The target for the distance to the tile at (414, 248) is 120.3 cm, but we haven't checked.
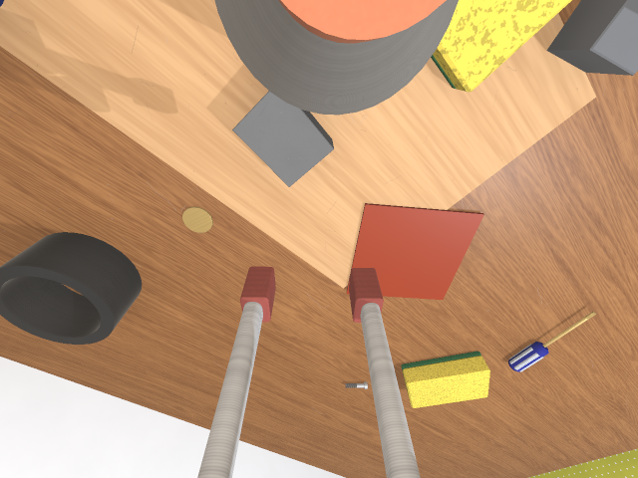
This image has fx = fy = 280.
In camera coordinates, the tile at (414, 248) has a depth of 26.1 cm.
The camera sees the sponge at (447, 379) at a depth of 34.4 cm.
